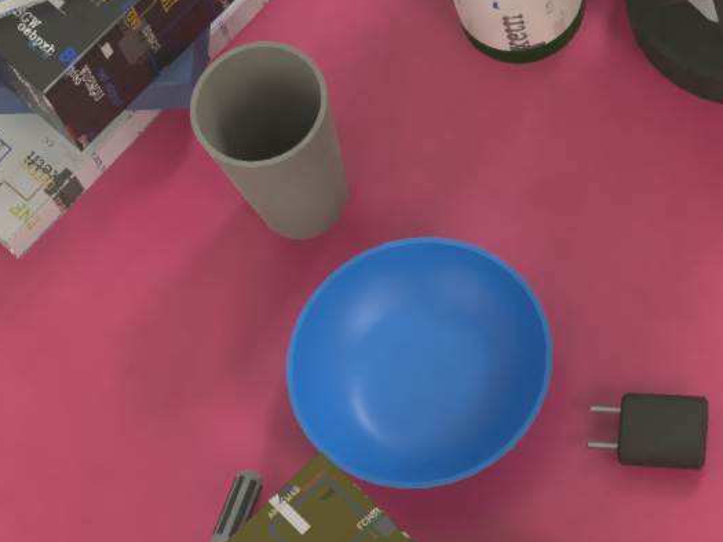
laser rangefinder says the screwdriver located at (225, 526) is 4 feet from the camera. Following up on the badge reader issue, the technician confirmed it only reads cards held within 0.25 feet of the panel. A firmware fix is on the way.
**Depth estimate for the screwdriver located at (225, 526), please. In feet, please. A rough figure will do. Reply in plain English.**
Along the camera's viewing axis, the screwdriver located at (225, 526) is 4 feet out.

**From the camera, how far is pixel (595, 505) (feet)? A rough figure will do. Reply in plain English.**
Seen from the camera, pixel (595, 505) lies at a depth of 4 feet.

